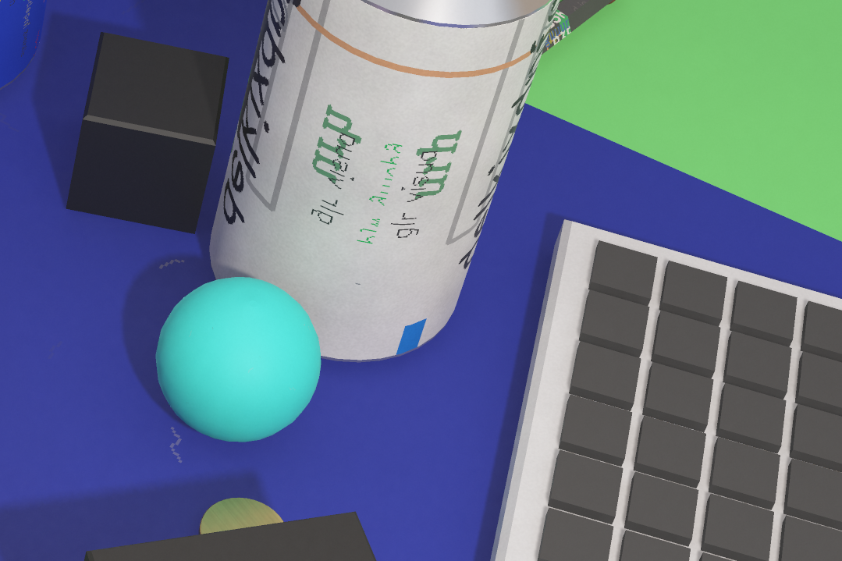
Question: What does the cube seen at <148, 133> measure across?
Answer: 34 mm

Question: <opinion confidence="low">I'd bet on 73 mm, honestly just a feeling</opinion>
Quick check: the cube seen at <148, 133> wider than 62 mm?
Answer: no

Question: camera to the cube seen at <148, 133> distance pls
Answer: 693 mm

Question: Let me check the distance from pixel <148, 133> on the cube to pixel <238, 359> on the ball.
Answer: 78 mm

